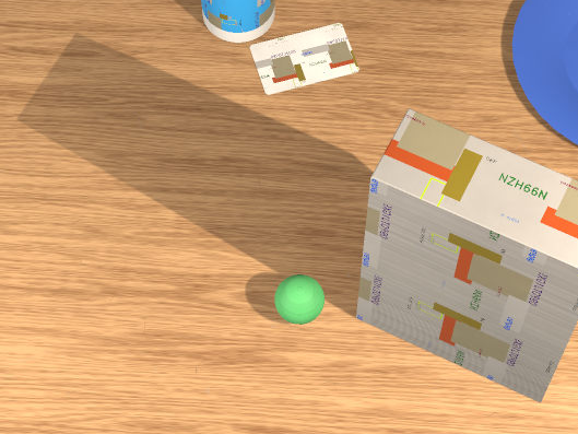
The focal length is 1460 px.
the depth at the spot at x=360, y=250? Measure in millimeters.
1201 mm.
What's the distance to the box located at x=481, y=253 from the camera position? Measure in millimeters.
979 mm.
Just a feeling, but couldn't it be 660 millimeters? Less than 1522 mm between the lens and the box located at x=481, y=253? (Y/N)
Y.
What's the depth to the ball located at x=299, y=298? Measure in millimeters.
1139 mm.
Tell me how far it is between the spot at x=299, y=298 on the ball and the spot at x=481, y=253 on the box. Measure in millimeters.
205 mm.
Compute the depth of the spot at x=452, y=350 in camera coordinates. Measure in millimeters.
1135 mm.
